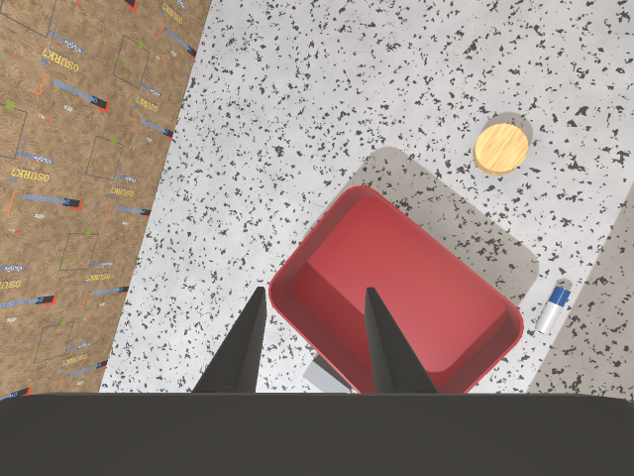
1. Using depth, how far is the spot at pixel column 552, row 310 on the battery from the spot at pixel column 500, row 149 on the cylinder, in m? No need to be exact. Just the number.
0.17
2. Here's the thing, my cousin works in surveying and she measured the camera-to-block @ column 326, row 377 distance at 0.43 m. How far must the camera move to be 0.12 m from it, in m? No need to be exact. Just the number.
0.31
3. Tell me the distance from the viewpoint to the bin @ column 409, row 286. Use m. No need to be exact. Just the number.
0.44
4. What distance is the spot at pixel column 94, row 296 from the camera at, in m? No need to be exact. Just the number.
0.69
